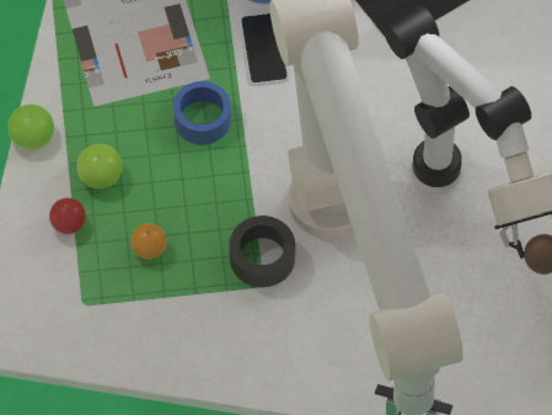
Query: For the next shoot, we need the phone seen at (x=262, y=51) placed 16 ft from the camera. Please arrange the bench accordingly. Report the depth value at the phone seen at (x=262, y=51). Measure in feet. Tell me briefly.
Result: 17.7 ft, roughly.
